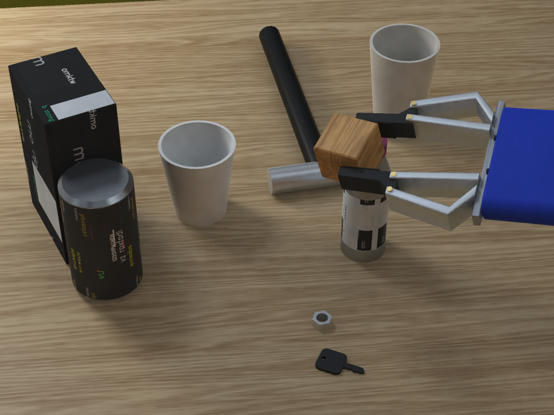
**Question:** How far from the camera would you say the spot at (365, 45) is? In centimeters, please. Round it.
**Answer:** 141 centimetres.

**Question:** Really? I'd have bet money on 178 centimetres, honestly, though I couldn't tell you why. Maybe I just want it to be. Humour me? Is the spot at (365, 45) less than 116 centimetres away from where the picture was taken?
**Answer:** No.

